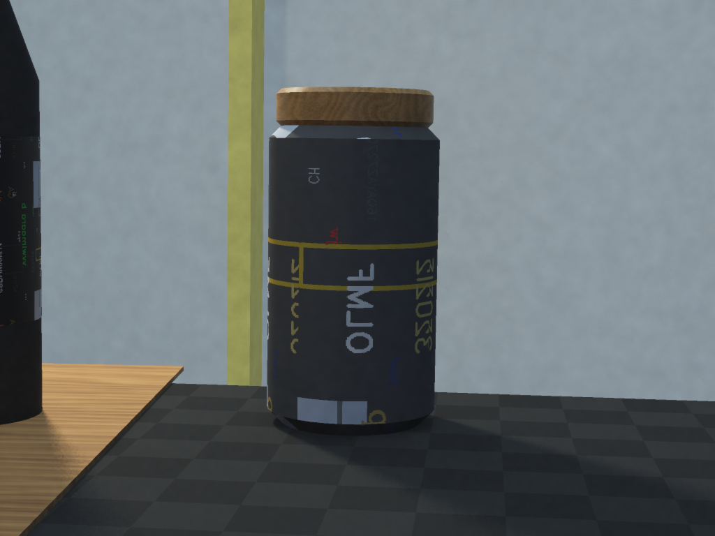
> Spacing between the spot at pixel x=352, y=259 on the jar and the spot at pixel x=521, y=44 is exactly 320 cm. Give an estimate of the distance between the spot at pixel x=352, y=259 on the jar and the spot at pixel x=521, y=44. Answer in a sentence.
Measured point to point, the spot at pixel x=352, y=259 on the jar and the spot at pixel x=521, y=44 are 320 cm apart.
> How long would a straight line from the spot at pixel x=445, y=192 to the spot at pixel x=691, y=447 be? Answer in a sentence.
The vector from the spot at pixel x=445, y=192 to the spot at pixel x=691, y=447 has a length of 323 cm.
